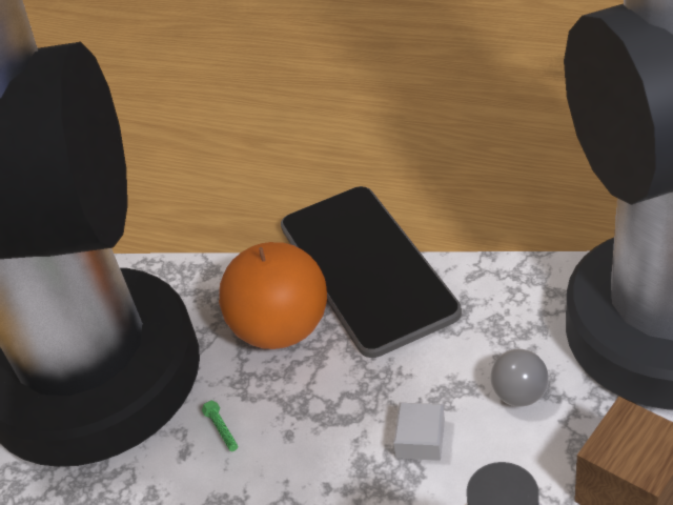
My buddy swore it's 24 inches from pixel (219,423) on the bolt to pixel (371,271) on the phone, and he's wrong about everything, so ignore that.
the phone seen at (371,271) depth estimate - 27 inches.
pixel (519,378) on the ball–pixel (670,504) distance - 4 inches.
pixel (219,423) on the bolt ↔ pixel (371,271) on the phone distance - 6 inches.
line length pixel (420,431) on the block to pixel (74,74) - 11 inches.
